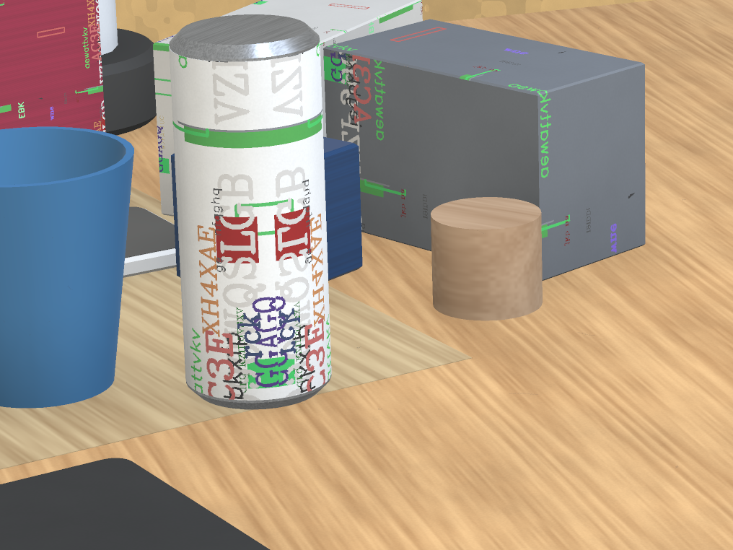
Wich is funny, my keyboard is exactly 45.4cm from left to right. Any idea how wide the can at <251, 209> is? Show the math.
Depth ≈ 110.0 cm
Opposite edges: (178, 214), (325, 209)
Apparent span = sqrt((325 - 178)^2 + (214 - 209)^2) = 147 px
Focal length ≈ 3110 px
Physical span = depth * apparent span / focal length = 110.0 * 147 / 3110 = 5.2 cm
